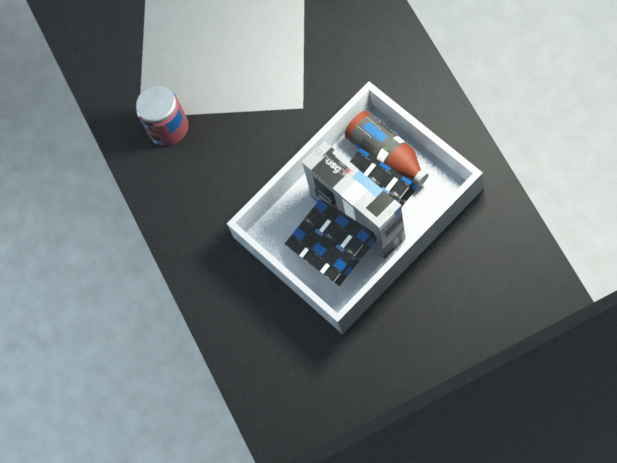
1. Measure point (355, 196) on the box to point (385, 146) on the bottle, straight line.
around 0.17m
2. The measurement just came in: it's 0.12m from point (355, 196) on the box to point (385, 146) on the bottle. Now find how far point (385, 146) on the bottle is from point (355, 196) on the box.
0.12m
